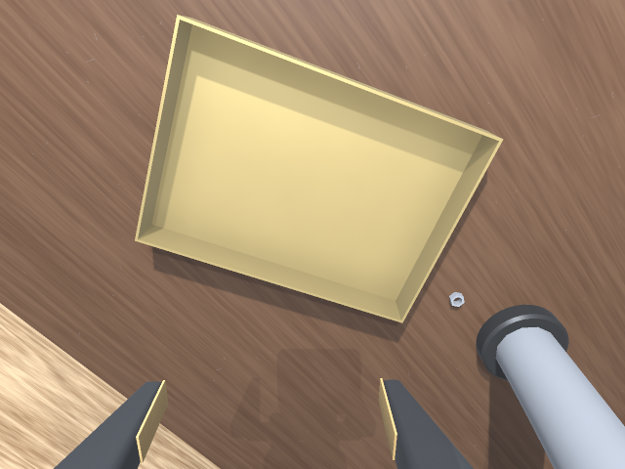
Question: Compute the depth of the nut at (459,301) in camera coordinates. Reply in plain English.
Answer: It's 42.8 centimeters away.

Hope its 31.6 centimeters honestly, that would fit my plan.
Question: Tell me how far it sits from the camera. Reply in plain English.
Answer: 42.8 centimeters or so.

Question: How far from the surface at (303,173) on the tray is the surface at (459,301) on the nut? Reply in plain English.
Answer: Approximately 21.2 centimeters.

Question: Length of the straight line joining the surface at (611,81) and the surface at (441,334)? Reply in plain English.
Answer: Close to 28.1 centimeters.

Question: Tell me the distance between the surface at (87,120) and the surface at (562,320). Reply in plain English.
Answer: It's about 51 centimeters.

